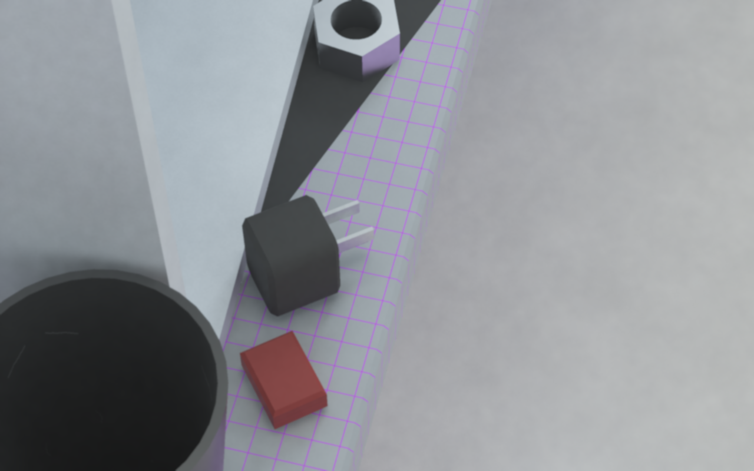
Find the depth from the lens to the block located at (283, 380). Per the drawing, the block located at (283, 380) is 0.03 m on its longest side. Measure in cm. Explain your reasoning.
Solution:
Physical size ≈ 3.0 cm (your figure)
Opposite edges: (264, 342), (303, 417)
Size in the image = √((303 - 264)² + (417 - 342)²) = 85 px
Focal length ≈ 1790 px
Distance = focal length · physical size / size in the image = 1790 · 3.0 / 85 = 63.2 cm
